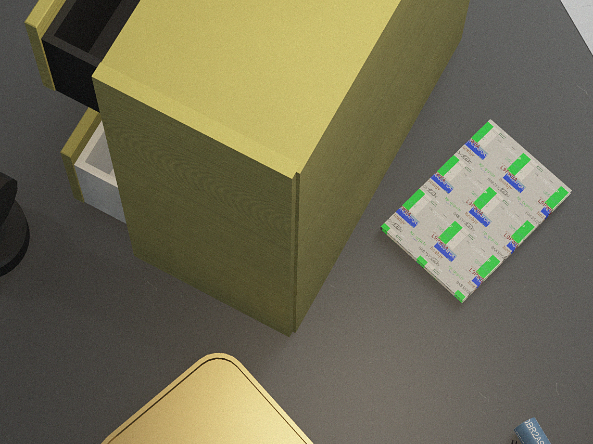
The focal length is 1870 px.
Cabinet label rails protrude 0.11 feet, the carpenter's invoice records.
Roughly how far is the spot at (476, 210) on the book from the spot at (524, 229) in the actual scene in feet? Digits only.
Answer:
0.2
